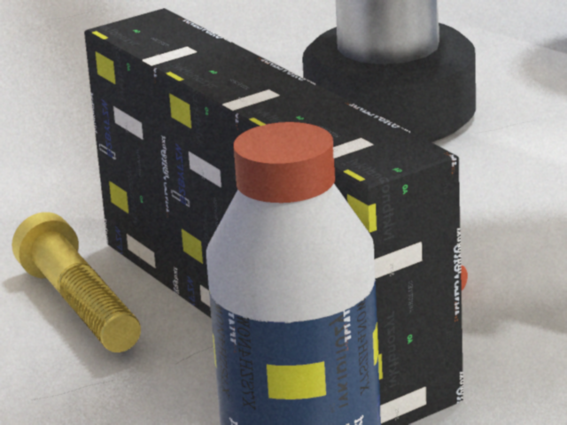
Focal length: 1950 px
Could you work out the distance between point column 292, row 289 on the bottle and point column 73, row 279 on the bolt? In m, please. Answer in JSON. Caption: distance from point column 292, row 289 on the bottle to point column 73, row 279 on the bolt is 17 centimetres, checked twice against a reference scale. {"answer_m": 0.17}
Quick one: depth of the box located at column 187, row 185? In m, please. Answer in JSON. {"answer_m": 0.731}
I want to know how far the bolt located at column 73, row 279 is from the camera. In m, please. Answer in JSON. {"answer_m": 0.743}
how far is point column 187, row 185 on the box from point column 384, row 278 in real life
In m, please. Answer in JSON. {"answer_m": 0.117}
